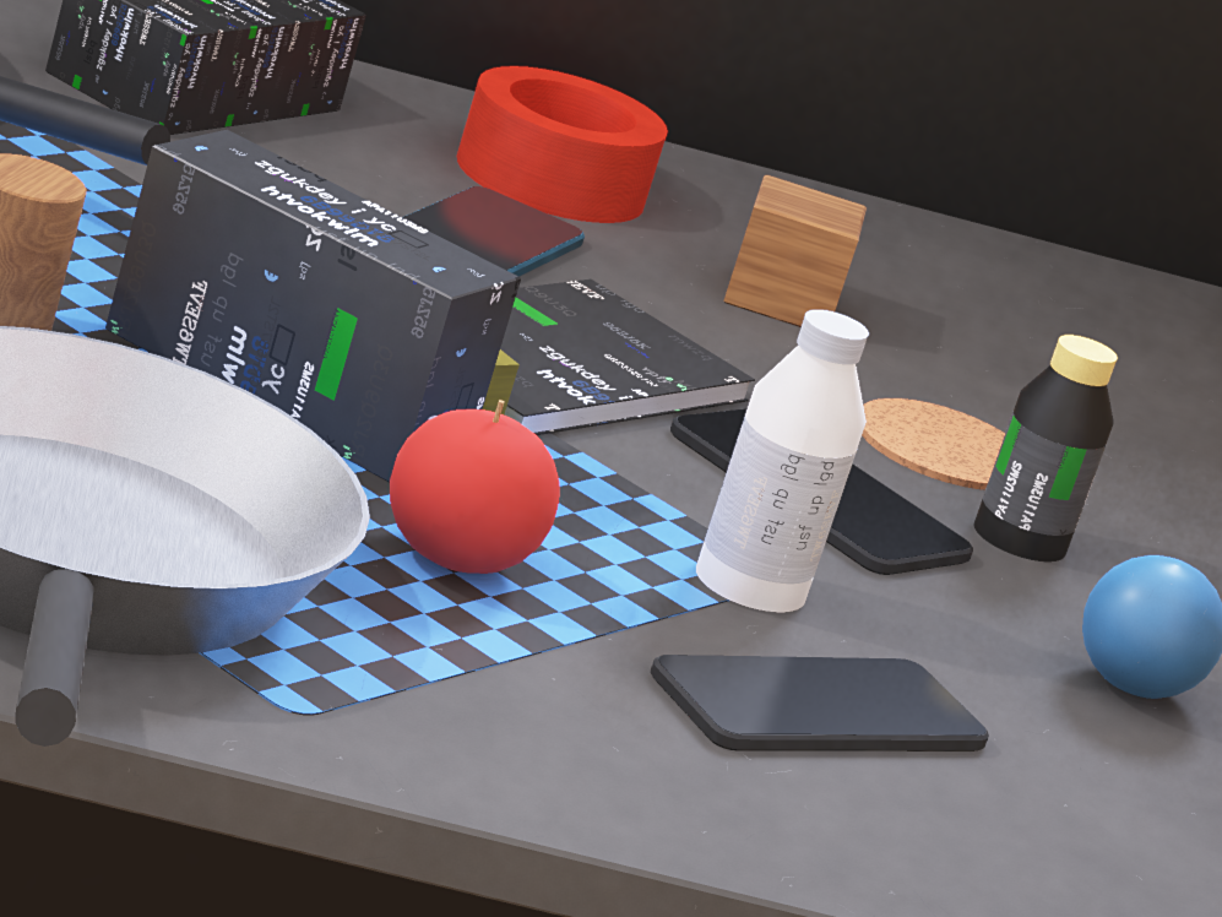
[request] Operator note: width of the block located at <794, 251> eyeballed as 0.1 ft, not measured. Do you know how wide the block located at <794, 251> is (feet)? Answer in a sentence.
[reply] It's about 0.2 ft across.
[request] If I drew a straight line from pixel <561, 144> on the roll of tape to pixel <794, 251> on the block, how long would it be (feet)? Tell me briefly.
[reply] Around 0.5 ft, point to point.
